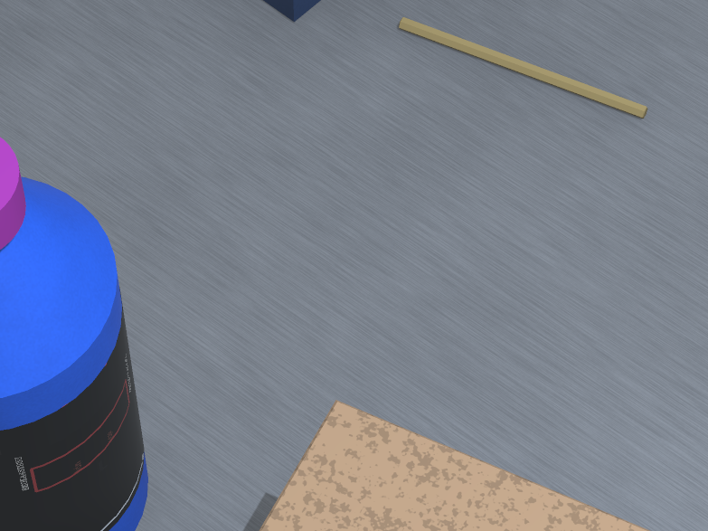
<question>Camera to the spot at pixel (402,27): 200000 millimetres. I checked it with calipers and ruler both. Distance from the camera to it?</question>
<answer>About 766 millimetres, going by the photo. Is 200000 millimetres a typo?</answer>
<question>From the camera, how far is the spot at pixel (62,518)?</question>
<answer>629 millimetres</answer>
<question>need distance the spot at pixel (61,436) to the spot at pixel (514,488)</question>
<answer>111 millimetres</answer>
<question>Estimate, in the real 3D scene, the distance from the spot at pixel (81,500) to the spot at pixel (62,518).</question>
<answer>7 millimetres</answer>
